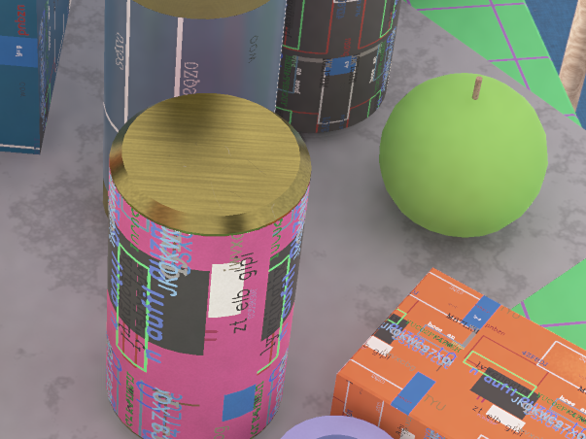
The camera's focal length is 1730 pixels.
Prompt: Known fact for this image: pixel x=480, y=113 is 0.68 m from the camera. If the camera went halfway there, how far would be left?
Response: 0.34 m

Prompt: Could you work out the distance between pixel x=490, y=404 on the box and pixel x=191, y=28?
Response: 0.17 m

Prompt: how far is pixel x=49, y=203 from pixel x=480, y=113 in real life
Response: 0.18 m

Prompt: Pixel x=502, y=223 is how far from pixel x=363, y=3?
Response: 0.105 m

